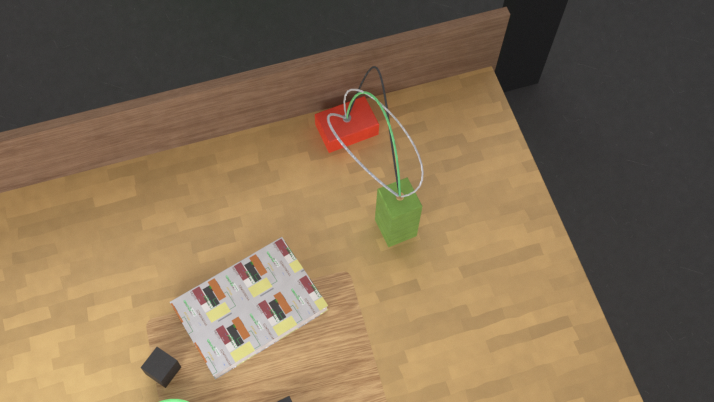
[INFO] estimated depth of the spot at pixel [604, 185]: 2.8 m.
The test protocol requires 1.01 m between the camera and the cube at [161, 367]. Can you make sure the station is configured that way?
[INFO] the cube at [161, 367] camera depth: 1.57 m.
